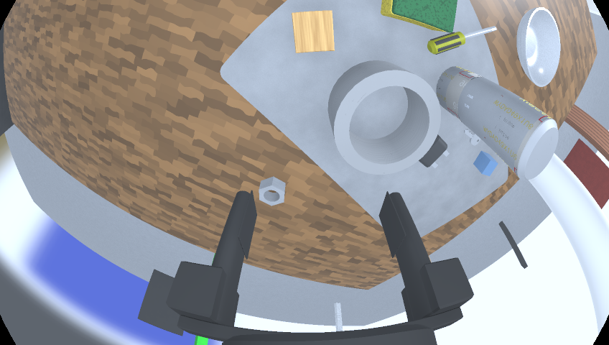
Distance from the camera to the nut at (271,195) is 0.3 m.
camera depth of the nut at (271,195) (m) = 0.3
